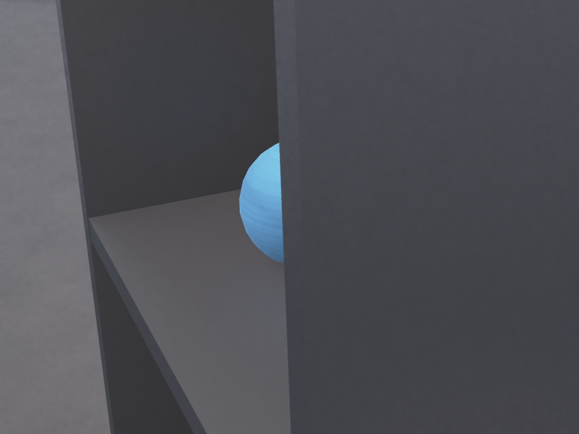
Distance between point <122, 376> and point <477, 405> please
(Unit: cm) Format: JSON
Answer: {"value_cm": 32.7}
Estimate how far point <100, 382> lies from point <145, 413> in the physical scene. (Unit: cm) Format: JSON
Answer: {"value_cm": 25.4}
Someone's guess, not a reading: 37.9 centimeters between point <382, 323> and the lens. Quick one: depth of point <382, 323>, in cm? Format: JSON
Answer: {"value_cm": 26.2}
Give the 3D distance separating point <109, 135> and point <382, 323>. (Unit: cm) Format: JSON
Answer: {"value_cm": 29}
